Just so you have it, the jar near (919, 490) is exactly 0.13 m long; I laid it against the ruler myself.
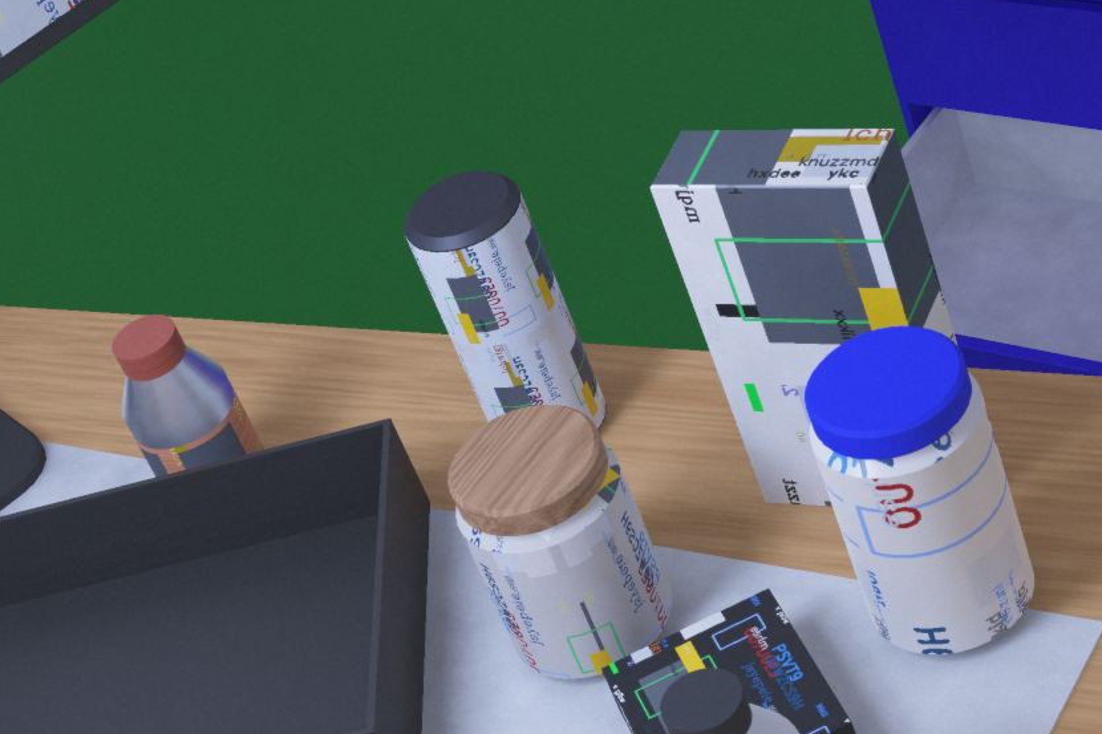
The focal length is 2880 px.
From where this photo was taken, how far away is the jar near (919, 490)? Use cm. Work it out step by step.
Physical span = 13.0 cm (given)
Opposite edges: (871, 331), (963, 649)
Span in the image = √((963 − 871)² + (649 − 331)²) = 331 px
Depth = focal length × physical span / span in the image = 2880 × 13.0 / 331 = 113.1 cm
